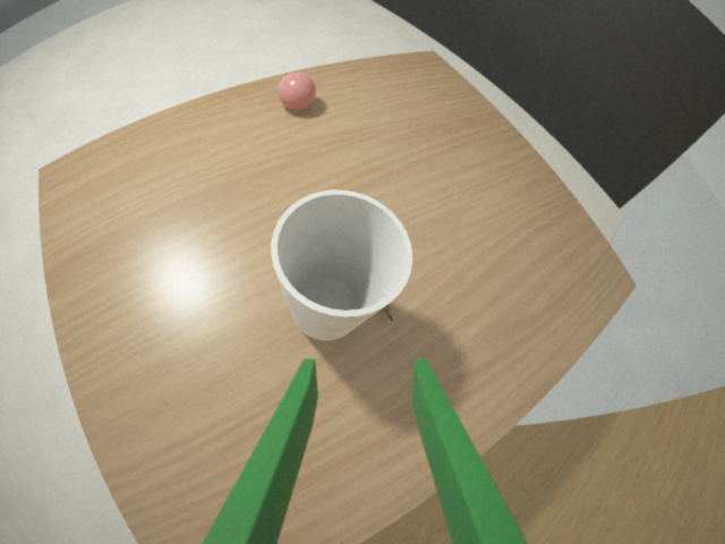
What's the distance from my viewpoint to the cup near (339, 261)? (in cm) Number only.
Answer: 24.7
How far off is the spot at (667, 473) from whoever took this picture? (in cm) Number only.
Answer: 32.6
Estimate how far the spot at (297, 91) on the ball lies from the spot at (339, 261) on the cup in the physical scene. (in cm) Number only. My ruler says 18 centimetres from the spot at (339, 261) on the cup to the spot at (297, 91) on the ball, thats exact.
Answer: 18
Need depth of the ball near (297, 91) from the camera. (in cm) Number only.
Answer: 30
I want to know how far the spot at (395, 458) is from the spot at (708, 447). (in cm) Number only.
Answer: 47.5
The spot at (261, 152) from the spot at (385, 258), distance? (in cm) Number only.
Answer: 17.5
